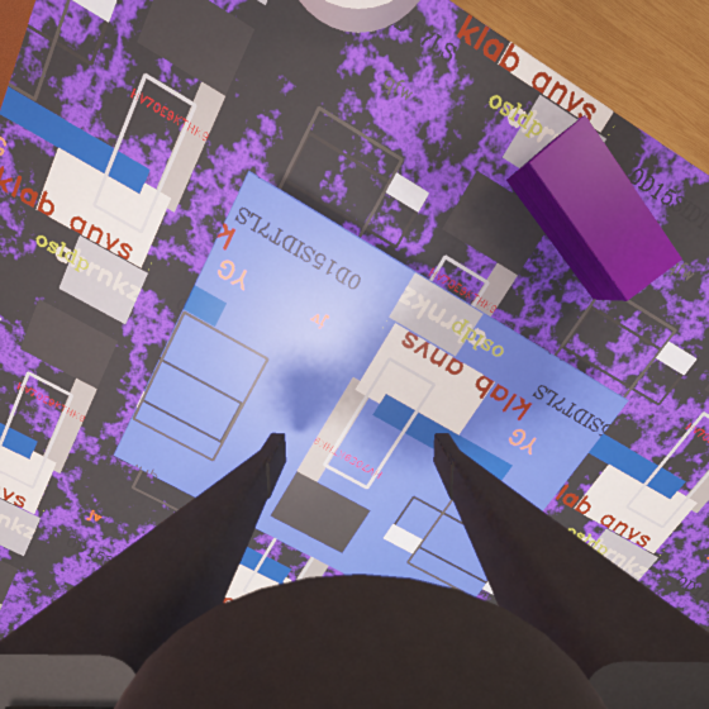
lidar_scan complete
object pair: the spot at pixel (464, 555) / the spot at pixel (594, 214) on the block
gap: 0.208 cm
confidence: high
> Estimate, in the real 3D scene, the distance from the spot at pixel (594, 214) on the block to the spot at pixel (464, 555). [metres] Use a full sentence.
Roughly 0.208 meters. The 0.208 cm figure must have the wrong number or unit.
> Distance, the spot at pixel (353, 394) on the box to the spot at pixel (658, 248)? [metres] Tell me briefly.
Close to 0.185 meters.
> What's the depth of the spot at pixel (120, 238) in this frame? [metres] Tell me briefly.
0.219 meters, roughly.
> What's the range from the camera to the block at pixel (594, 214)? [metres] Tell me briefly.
Looks like 0.183 meters.
